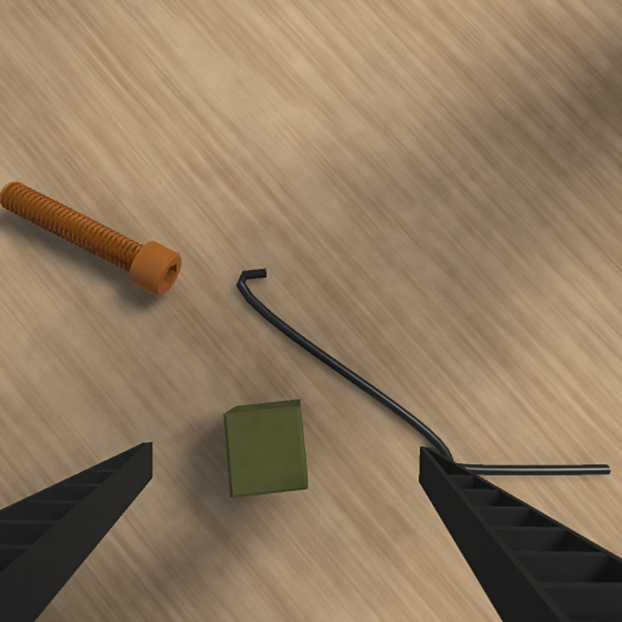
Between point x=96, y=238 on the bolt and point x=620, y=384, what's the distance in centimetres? 28.4
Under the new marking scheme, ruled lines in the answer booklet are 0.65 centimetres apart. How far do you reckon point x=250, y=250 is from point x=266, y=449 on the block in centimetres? 10.6
